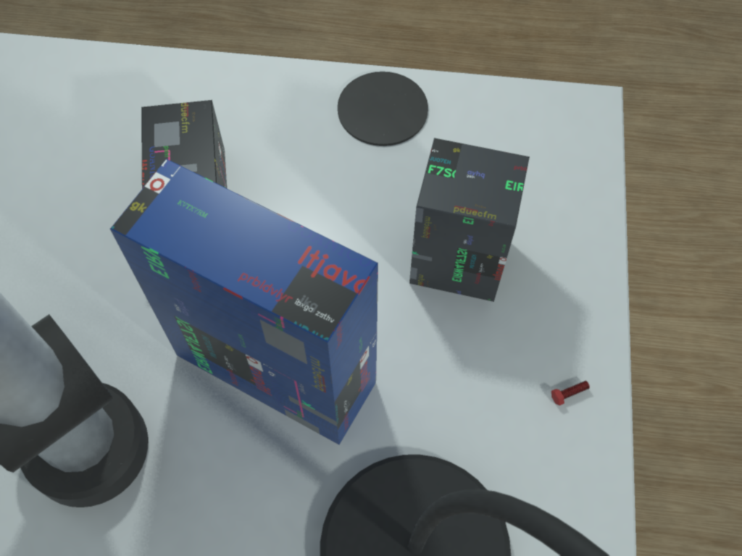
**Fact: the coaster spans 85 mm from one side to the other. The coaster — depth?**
Depth: 804 mm.

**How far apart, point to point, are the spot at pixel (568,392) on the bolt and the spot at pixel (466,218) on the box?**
168 mm

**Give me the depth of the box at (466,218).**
The camera is 612 mm from the box at (466,218).

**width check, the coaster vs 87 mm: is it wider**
No.

